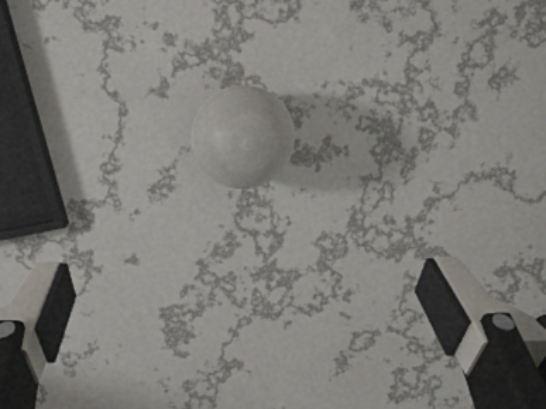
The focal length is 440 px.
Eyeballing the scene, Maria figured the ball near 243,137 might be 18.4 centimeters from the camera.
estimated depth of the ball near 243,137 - 20.7 centimeters
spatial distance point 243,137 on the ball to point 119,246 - 11.6 centimeters
